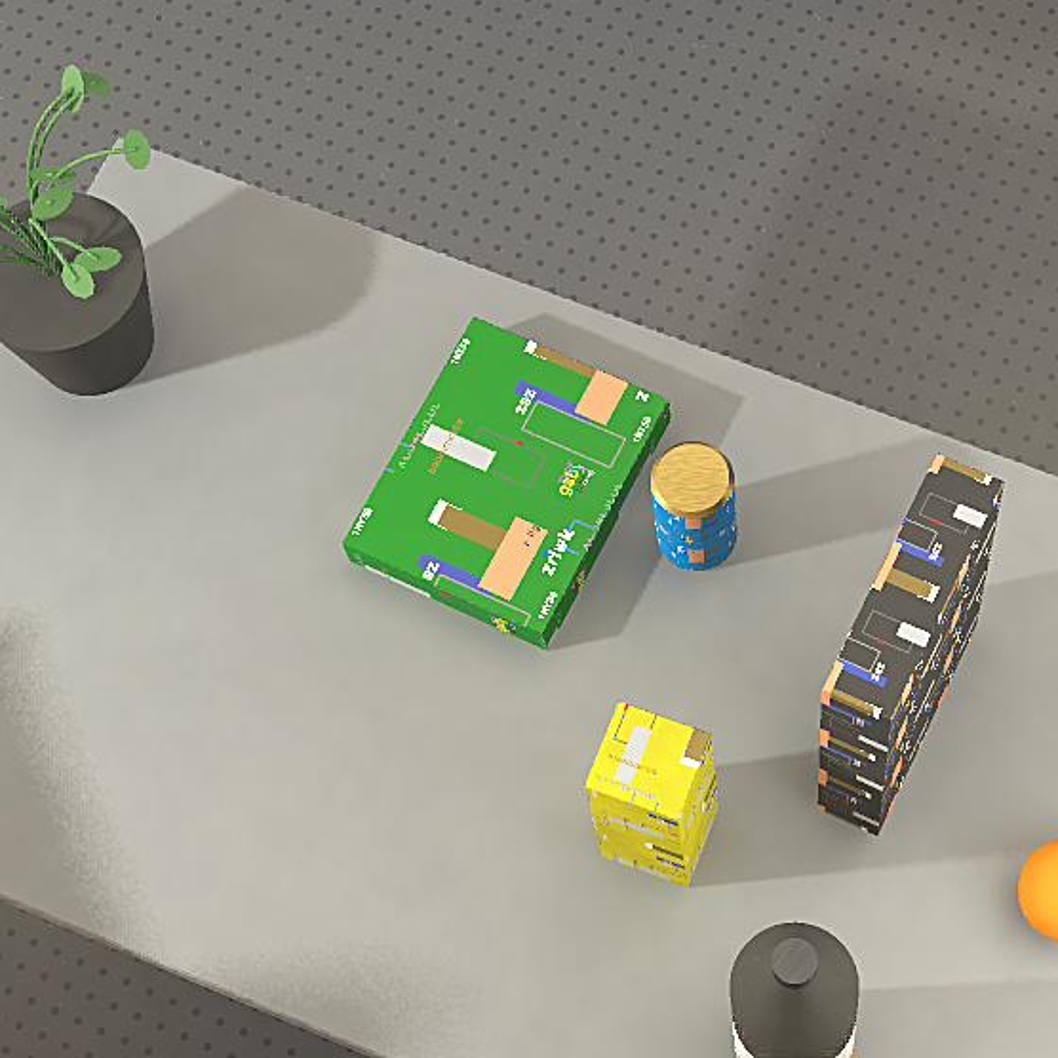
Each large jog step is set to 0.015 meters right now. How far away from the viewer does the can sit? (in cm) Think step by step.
Physical size ≈ 6.4 cm
Opposite edges: (653, 506), (735, 506)
Size in the image = 735 − 653 = 82 px
Focal length ≈ 2550 px
Distance from the camera = focal length × physical size / size in the image = 2550 × 6.4 / 82 = 199.0 cm
